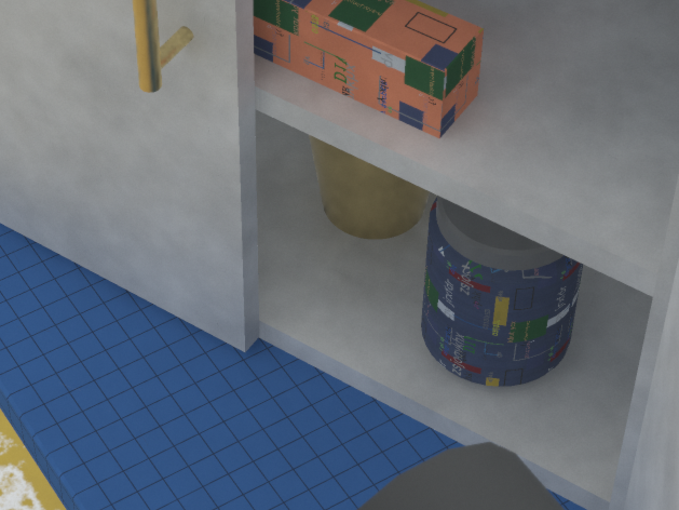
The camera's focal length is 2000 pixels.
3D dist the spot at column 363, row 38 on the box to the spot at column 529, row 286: 16.4 centimetres.
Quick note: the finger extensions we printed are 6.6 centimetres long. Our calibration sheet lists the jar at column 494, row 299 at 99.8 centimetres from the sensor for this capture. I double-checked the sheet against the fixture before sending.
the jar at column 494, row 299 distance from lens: 99.8 centimetres.
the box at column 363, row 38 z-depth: 91.5 centimetres.
